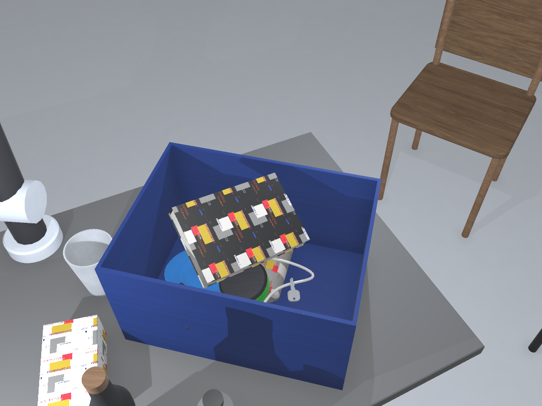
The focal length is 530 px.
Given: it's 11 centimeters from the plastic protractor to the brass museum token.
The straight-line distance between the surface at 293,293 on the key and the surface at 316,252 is 20 centimeters.
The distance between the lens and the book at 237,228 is 88 centimeters.
